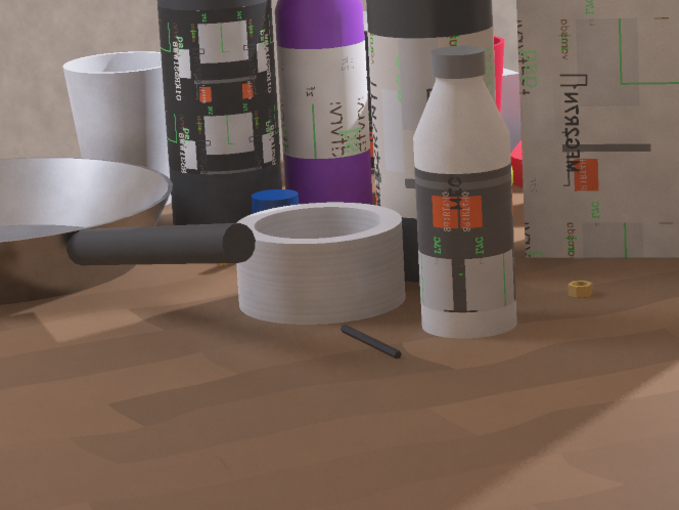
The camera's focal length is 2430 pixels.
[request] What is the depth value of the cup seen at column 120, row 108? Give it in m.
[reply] 1.663 metres
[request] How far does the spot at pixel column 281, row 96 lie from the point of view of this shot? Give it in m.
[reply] 1.649 metres
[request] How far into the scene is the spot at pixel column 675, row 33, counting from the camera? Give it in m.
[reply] 1.46 metres
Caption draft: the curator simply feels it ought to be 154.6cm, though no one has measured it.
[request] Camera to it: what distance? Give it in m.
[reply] 1.46 metres
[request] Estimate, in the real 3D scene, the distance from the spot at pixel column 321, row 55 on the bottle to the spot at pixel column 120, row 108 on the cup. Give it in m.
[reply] 0.148 metres
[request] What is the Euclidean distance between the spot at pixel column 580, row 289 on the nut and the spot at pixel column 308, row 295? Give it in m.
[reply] 0.161 metres
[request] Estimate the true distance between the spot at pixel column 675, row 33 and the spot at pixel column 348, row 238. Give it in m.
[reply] 0.241 metres
